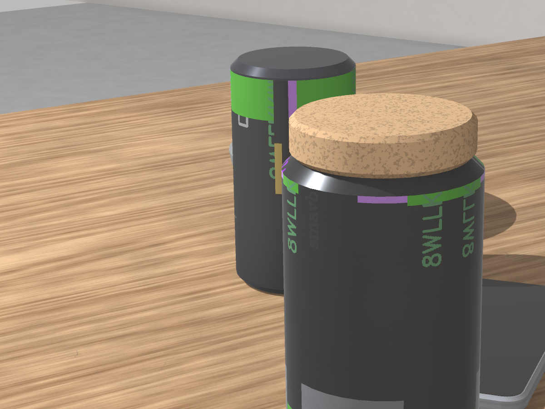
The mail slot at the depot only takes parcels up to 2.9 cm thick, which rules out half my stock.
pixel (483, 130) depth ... 108.5 cm
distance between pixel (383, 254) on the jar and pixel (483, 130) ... 60.2 cm
